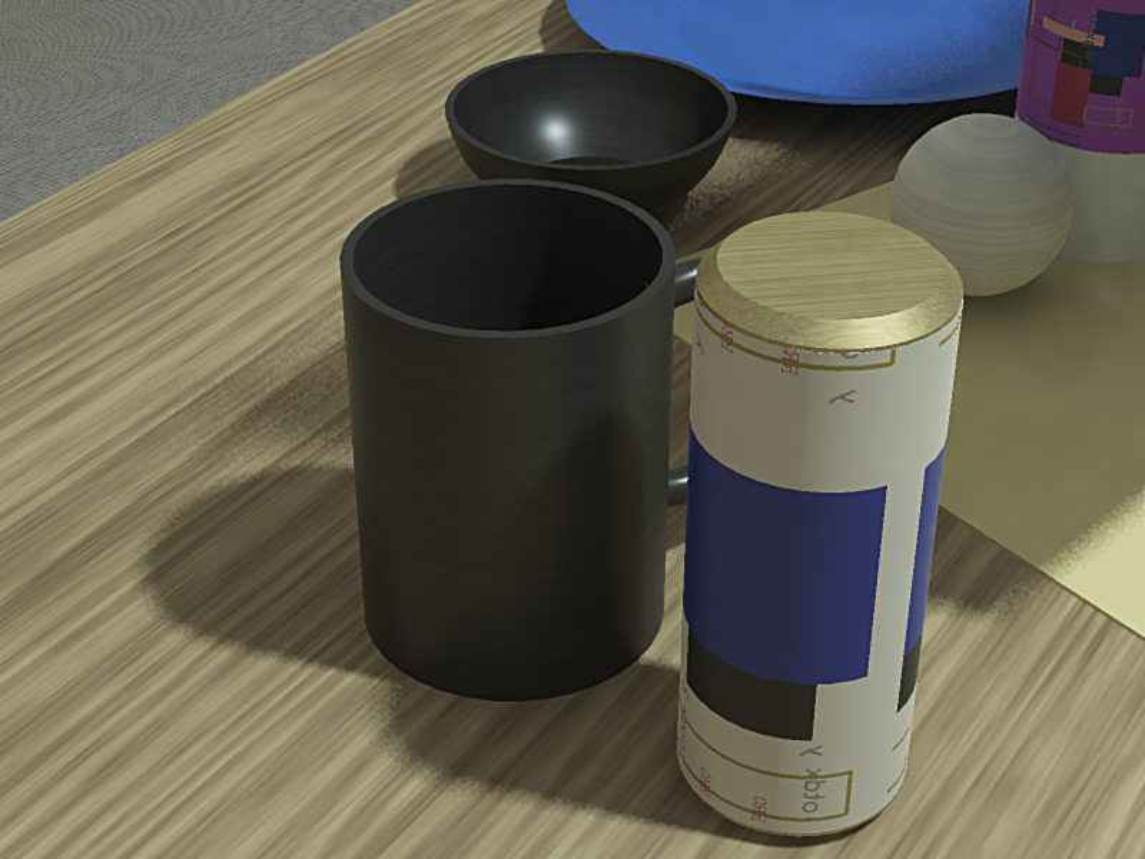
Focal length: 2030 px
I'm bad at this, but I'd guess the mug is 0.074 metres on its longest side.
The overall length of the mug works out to 0.128 metres.
